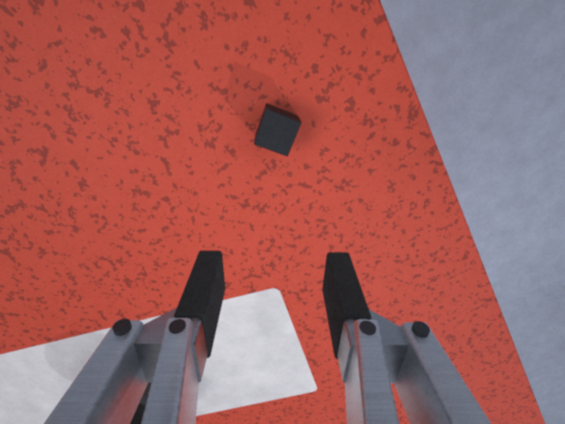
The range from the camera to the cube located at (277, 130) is 0.21 meters.
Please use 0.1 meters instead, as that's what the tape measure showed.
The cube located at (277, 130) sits 0.1 meters from the camera.
